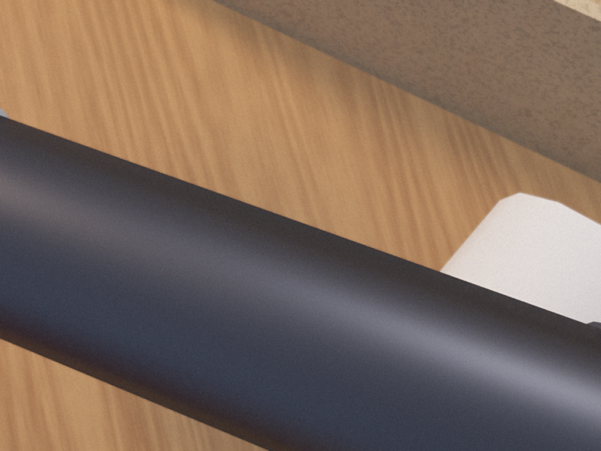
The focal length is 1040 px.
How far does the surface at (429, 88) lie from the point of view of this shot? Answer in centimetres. 62.4 centimeters.
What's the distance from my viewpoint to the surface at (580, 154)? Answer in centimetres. 60.4 centimeters.
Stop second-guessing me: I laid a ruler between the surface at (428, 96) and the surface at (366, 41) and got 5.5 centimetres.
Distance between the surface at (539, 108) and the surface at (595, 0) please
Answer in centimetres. 12.2 centimeters.
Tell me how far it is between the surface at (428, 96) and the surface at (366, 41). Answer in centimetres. 5.5 centimeters.
